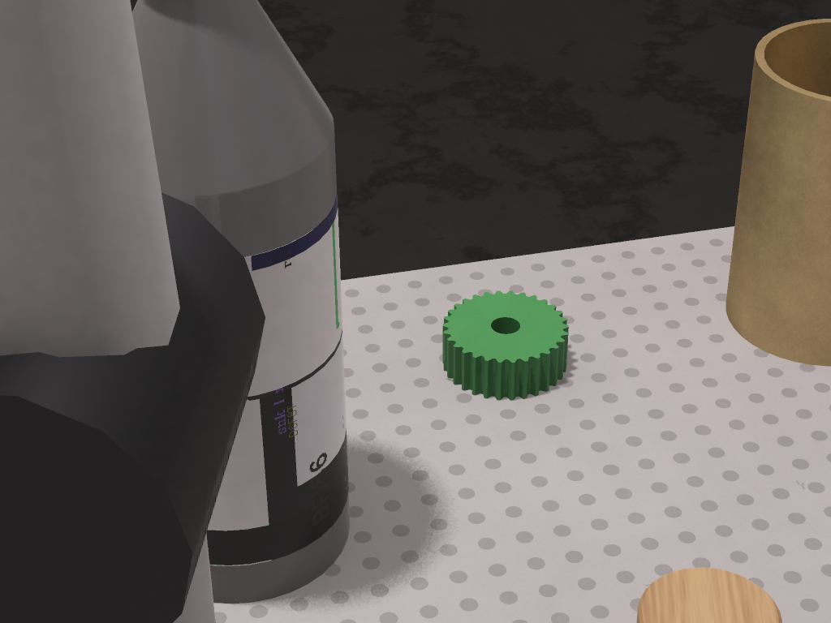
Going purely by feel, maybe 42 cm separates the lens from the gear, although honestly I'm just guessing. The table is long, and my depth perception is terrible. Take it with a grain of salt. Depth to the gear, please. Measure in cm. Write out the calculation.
Real size: about 4.3 cm
Edges: (442, 342), (566, 349)
Size in the image = sqrt((566 - 442)^2 + (349 - 342)^2) = 124 px
Focal length: about 1690 px
Distance from the camera = focal length * real size / size in the image = 1690 * 4.3 / 124 = 58.6 cm
